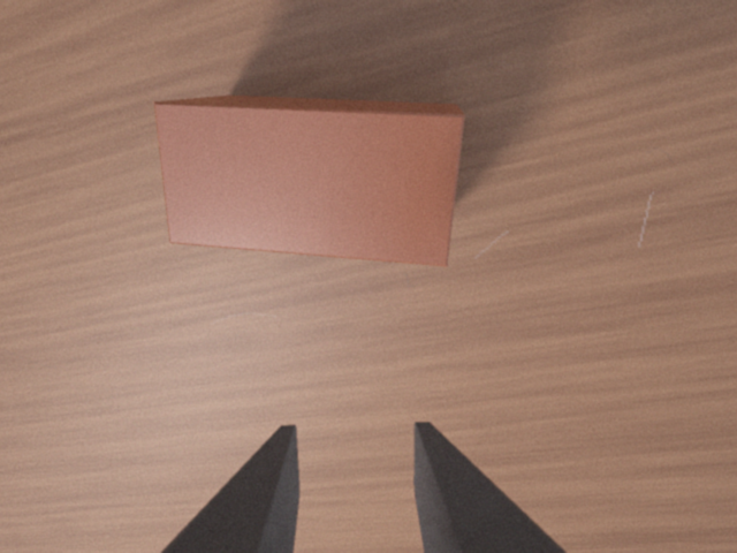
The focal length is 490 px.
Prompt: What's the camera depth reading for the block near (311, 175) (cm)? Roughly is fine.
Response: 13

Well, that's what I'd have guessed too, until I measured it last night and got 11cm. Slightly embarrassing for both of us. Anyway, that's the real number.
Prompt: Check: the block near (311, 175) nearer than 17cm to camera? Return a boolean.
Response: True

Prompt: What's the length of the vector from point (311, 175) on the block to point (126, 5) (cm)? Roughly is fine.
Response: 9

